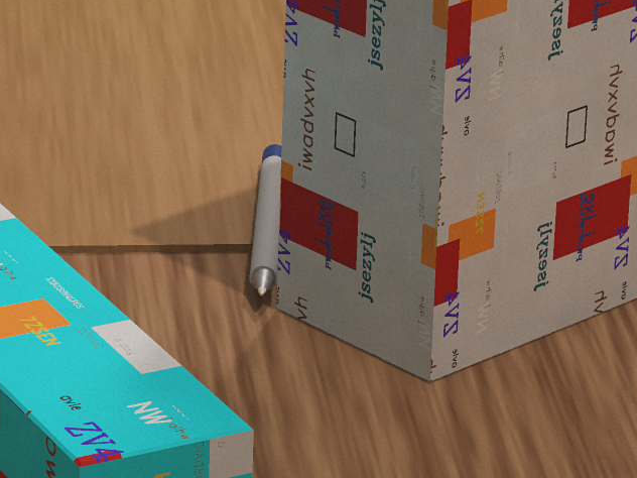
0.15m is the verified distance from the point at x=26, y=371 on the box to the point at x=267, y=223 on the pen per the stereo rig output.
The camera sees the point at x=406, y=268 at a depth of 0.942m.
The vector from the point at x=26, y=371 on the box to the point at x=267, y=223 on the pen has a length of 0.15m.
